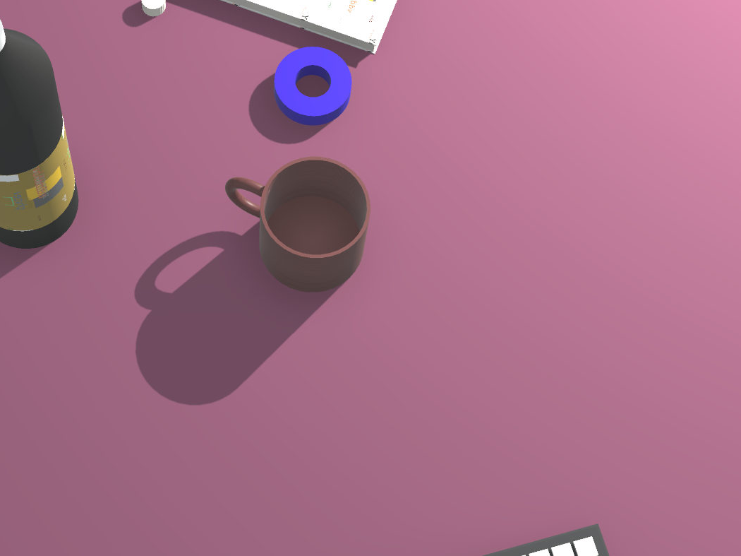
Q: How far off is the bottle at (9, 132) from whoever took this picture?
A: 1.35 metres
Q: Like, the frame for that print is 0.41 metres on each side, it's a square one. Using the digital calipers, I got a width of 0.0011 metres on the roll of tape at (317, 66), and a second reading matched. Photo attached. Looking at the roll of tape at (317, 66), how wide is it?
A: I think there's been a mix-up: it looks like 0.07 metres, not 0.0011 metres.
